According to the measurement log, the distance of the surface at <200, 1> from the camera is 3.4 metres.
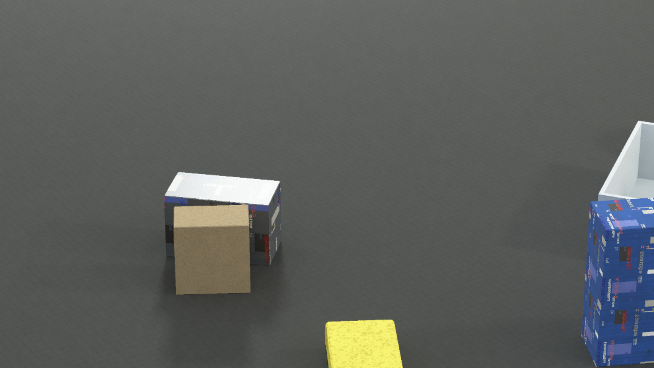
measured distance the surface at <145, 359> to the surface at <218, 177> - 0.32 metres
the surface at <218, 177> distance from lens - 2.62 metres
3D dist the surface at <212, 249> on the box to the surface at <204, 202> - 0.09 metres
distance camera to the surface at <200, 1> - 3.4 metres
